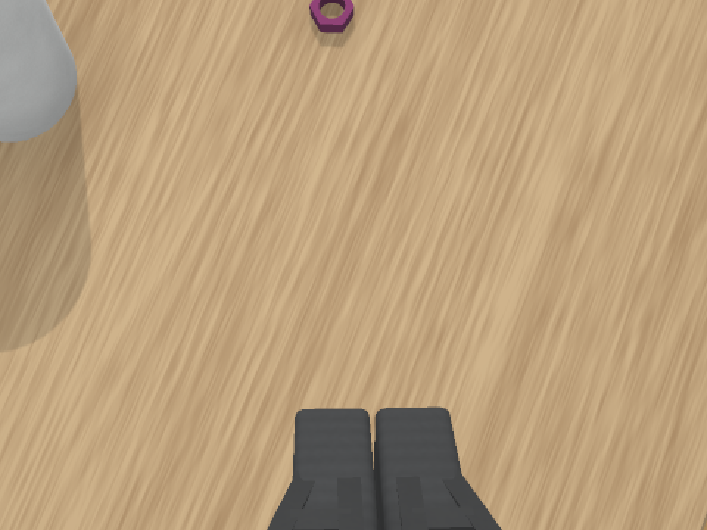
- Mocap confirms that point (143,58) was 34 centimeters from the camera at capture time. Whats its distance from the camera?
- 34 centimeters
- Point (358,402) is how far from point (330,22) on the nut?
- ~15.4 centimeters
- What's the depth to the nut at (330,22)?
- ~33.4 centimeters
